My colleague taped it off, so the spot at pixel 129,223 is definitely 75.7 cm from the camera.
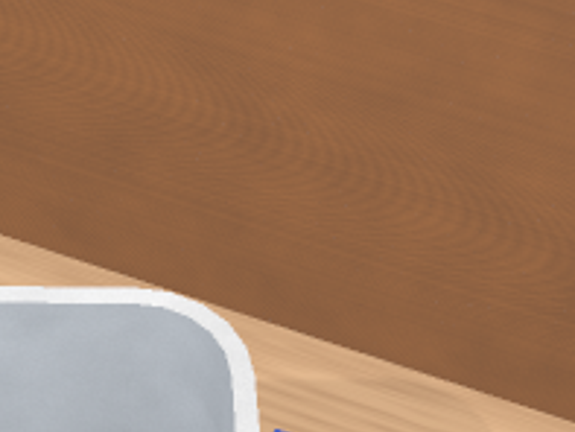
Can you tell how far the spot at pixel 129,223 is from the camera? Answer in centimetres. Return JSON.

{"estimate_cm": 75.7}

